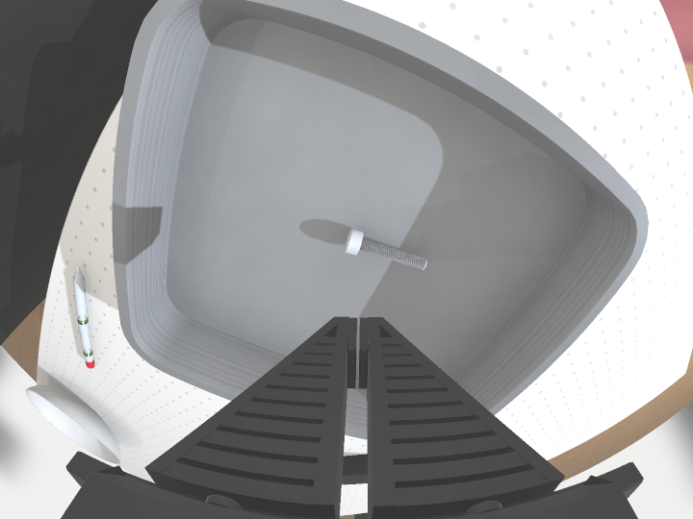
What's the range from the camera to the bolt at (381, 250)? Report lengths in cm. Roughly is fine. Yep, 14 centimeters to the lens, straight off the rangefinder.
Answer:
14
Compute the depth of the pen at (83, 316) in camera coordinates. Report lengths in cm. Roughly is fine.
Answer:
19
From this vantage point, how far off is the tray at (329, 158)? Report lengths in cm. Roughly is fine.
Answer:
13
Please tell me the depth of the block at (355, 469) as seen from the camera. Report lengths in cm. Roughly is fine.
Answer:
26
